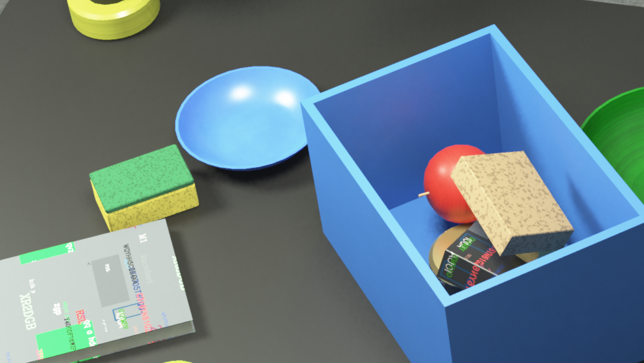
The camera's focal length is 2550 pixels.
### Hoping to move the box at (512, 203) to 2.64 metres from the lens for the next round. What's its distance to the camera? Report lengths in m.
2.24 metres or so.

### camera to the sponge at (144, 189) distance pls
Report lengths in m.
Maybe 2.47 metres.

